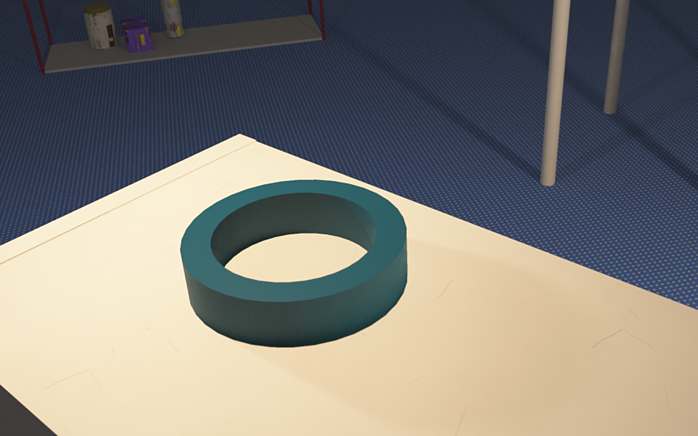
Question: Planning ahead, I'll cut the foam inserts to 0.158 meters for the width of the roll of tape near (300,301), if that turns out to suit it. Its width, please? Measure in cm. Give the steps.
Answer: Depth ≈ 35.7 cm
Opposite edges: (184, 274), (407, 252)
Size in the image = √((407 - 184)² + (274 - 252)²) = 224 px
Focal length ≈ 820 px
Real size = depth · size in the image / focal length = 35.7 · 224 / 820 = 9.8 cm
